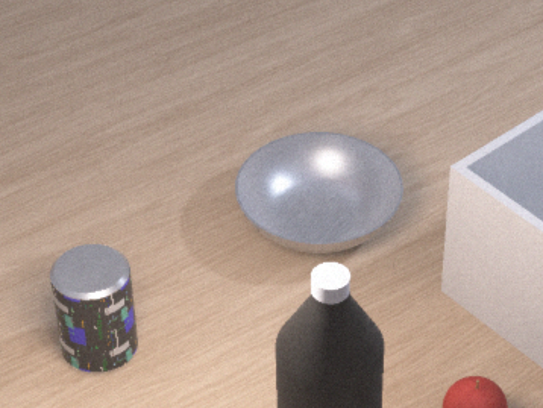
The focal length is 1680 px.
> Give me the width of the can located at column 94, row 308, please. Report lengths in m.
0.07 meters
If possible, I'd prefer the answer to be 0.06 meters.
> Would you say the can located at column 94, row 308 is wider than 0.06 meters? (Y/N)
Y
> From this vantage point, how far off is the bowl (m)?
1.83 meters
